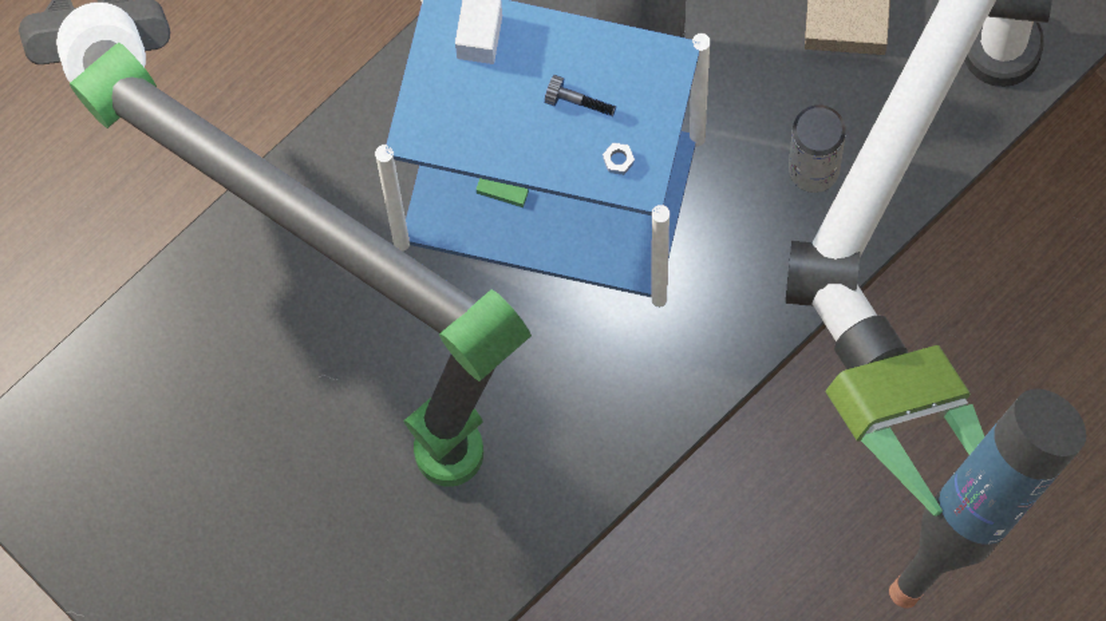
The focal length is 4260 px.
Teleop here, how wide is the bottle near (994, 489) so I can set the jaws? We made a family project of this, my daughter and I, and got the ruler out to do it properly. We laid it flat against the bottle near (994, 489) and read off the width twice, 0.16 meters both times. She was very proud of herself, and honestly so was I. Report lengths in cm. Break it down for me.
Physical size = 16.0 cm, as given
No estimate is needed, so the answer is 16.0 cm.
